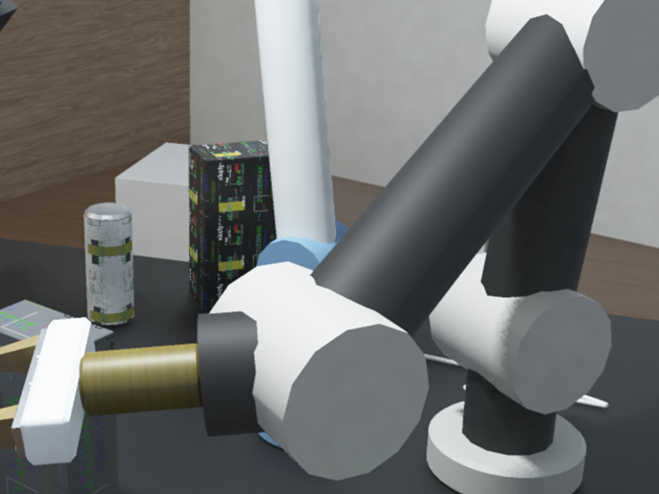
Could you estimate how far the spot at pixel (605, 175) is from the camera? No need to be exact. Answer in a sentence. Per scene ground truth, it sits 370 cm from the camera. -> That's 370 cm.
